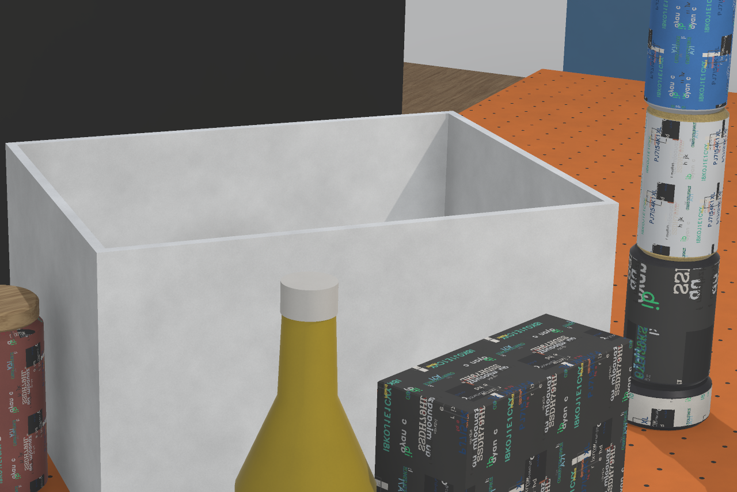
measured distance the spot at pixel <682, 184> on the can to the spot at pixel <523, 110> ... 44.3 in
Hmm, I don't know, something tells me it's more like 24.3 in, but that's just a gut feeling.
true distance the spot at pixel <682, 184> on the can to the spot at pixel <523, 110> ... 44.3 in
